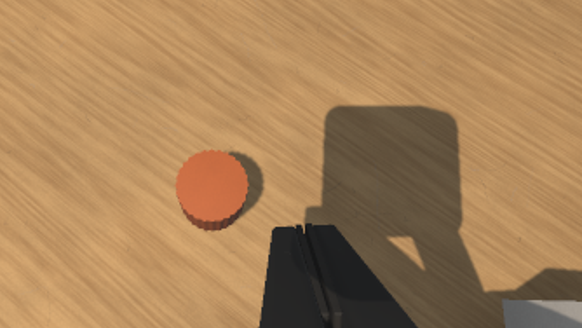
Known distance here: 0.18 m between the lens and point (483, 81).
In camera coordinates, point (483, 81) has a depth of 0.18 m.
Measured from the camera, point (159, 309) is 0.145 m away.
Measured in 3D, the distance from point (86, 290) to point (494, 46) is 0.163 m.
